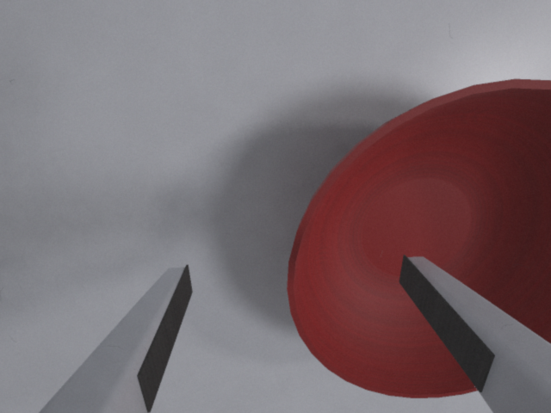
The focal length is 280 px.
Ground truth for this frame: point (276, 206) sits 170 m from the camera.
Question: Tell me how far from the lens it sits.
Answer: 170 m can't be right. It looks like about 166 millimeters.

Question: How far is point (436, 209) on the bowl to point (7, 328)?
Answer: 289 millimeters

